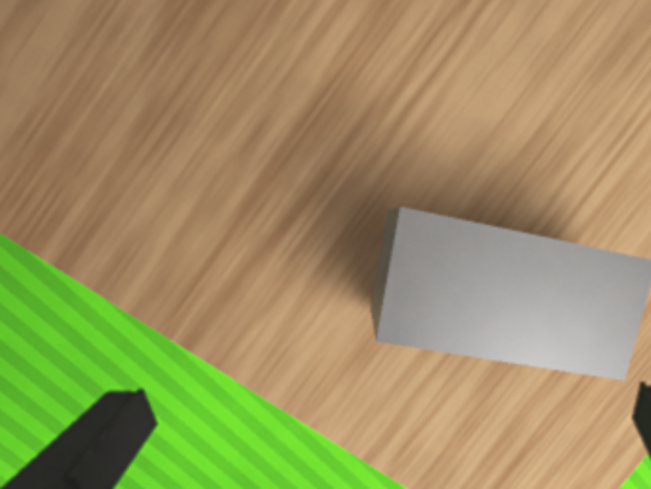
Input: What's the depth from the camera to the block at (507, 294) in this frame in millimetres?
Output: 190 mm, roughly.
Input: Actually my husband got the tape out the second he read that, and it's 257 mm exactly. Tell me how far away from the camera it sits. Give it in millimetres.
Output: I'll go with the given 257 mm.
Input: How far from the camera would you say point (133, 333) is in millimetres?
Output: The depth is 375 mm.
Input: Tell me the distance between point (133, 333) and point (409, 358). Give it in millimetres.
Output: It comes to 188 mm.
